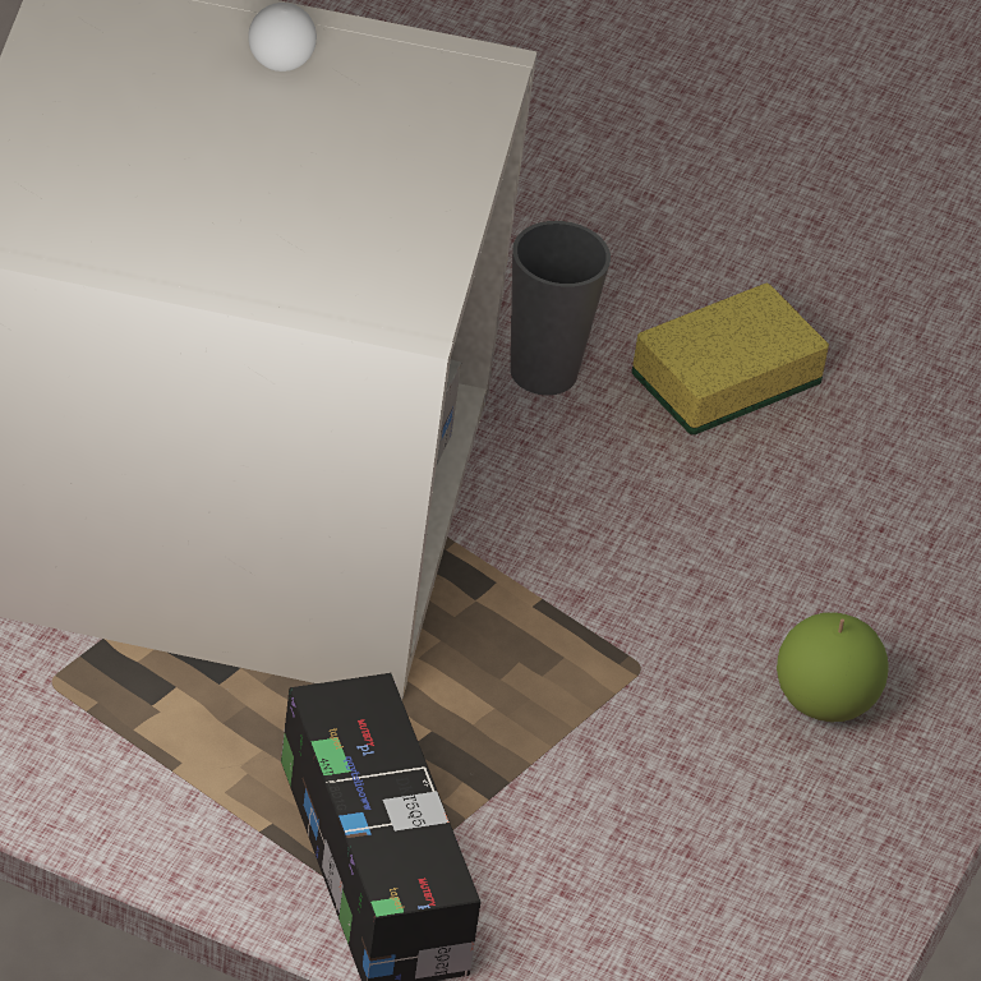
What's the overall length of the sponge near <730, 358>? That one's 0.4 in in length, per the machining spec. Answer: It looks closer to 0.4ft, so I'd double-check that 0.4 in.
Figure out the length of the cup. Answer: 0.4ft.
